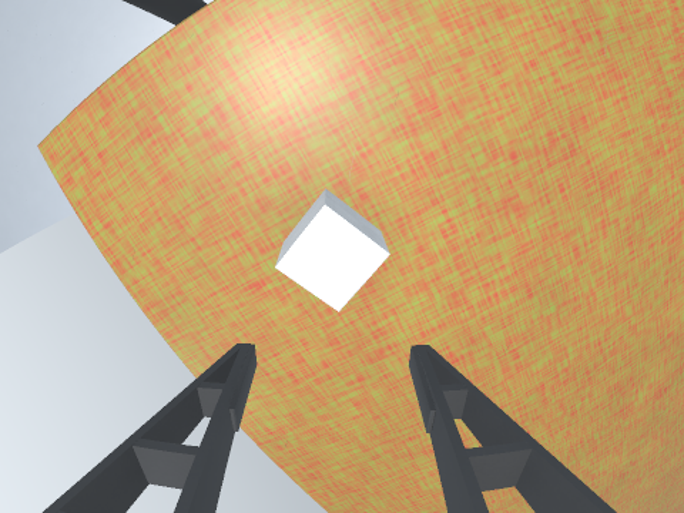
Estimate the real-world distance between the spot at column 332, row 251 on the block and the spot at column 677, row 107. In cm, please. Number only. 29.6
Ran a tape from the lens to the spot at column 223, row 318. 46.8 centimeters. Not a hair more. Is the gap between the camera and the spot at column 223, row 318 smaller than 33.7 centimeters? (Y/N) N
